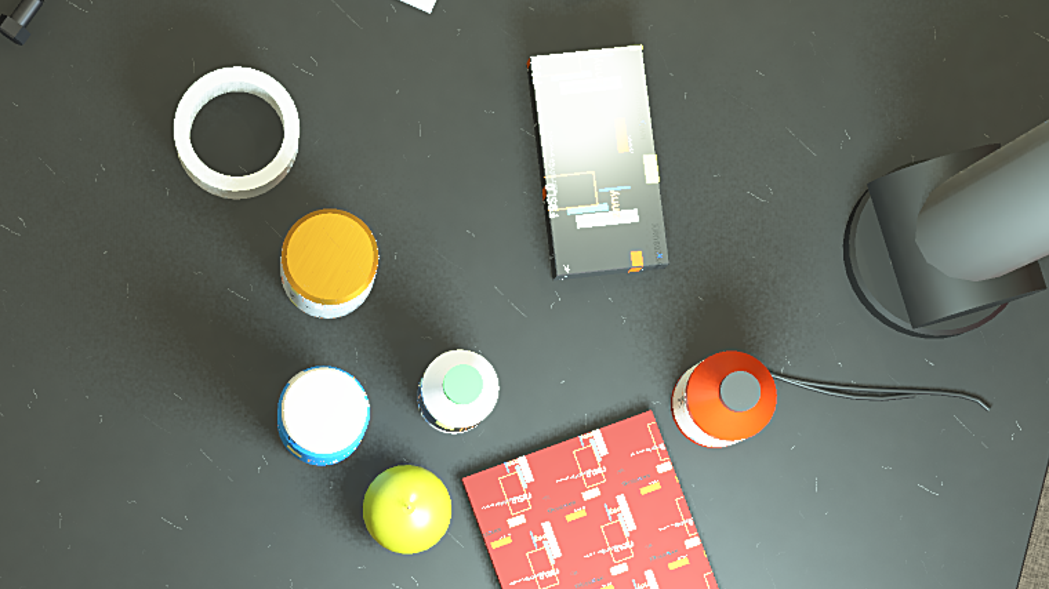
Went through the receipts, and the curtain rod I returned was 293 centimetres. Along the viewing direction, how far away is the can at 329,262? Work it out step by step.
Physical size ≈ 7.2 cm
Endpoints: (282, 260), (377, 266)
Size in the image = √((377 − 282)² + (266 − 260)²) = 95 px
Focal length ≈ 3140 px
Distance from the camera = focal length × physical size / size in the image = 3140 × 7.2 / 95 = 238.0 cm
